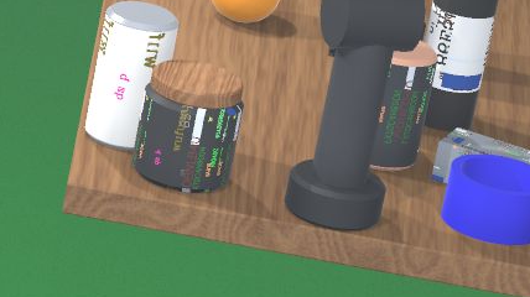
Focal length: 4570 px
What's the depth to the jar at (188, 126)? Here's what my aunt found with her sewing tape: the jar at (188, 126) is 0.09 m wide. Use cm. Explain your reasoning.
Physical size = 9.0 cm (your figure)
Opposite edges: (140, 116), (236, 135)
Apparent size = sqrt((236 - 140)^2 + (135 - 116)^2) = 98 px
Depth = focal length * physical size / apparent size = 4570 * 9.0 / 98 = 419.7 cm
